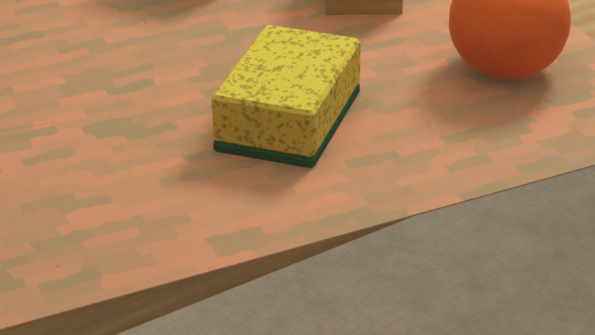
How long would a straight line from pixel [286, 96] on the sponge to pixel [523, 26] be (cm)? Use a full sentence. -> Measured point to point, pixel [286, 96] on the sponge and pixel [523, 26] are 14.3 centimeters apart.
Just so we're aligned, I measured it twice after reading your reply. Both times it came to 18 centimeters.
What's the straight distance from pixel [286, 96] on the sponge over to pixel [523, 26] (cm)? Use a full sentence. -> Measured point to point, pixel [286, 96] on the sponge and pixel [523, 26] are 18 centimeters apart.
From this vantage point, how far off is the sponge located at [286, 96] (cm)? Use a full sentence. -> The depth of the sponge located at [286, 96] is 103.5 centimeters.
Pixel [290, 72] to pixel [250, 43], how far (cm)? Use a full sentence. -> In the real scene, pixel [290, 72] and pixel [250, 43] are separated by 13.5 centimeters, point to point.
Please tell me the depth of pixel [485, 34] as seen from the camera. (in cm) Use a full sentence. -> Pixel [485, 34] is at a depth of 109.7 centimeters.
